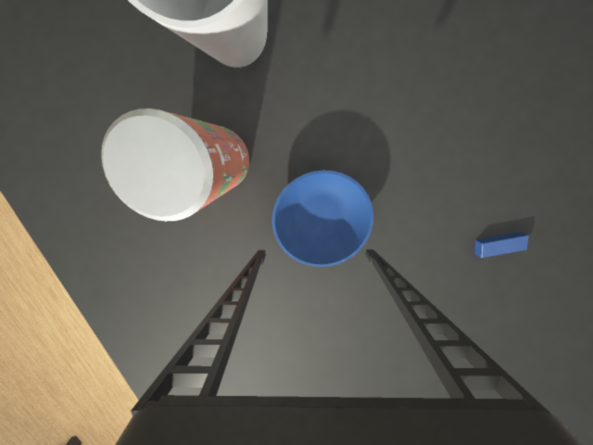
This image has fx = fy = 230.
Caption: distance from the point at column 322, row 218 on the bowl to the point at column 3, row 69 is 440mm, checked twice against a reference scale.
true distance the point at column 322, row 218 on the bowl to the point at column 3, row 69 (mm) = 440
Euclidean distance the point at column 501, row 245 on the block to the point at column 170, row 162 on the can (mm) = 439
